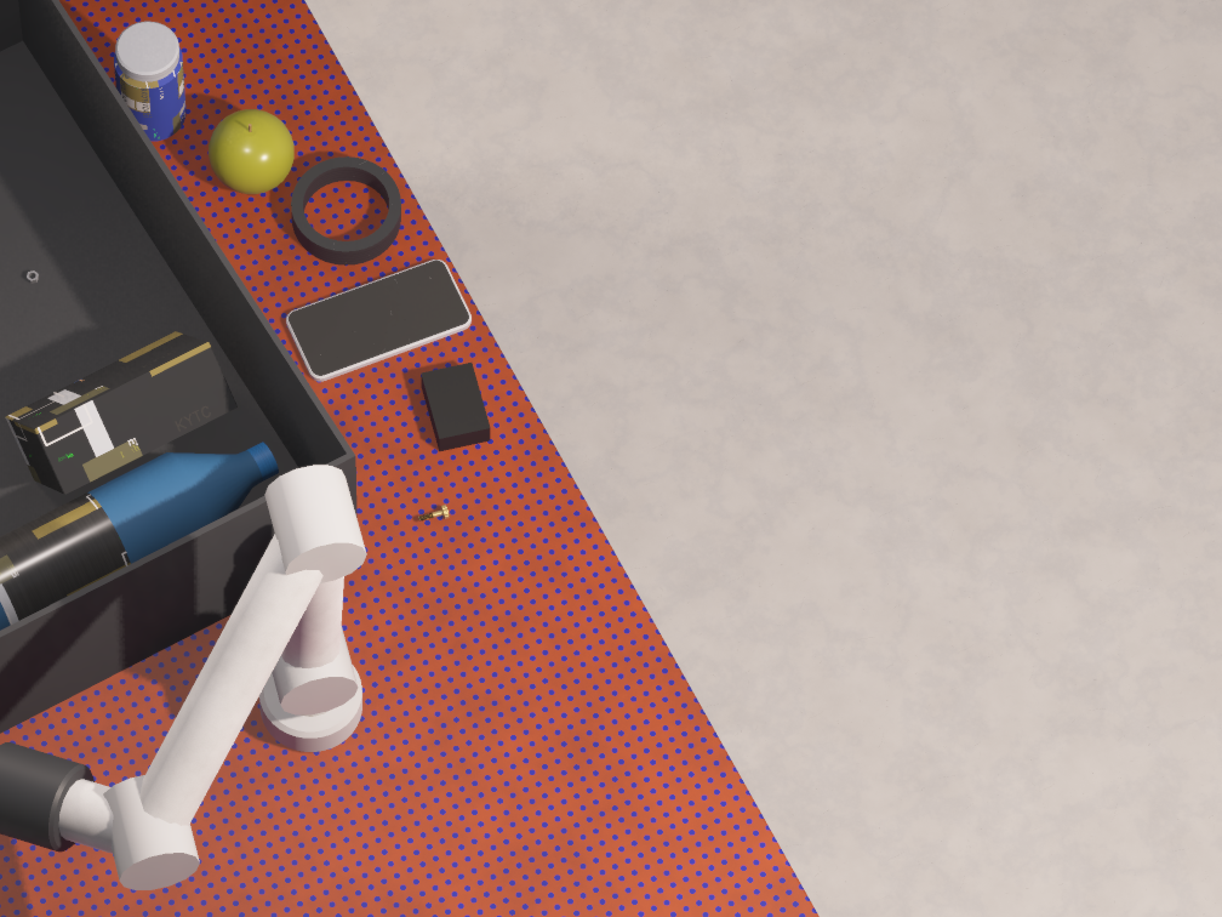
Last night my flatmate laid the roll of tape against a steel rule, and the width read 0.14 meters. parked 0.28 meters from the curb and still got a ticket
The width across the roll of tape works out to 0.14 meters.
